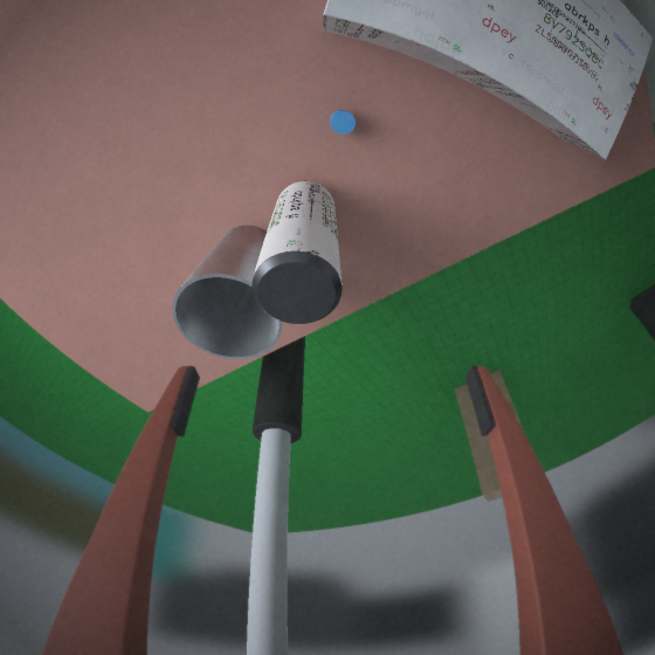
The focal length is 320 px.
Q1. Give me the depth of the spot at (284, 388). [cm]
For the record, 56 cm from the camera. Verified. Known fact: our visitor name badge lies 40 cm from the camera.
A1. 56 cm.

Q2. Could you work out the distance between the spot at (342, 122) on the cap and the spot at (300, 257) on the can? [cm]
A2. 13 cm.

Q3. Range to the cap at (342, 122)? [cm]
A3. 21 cm.

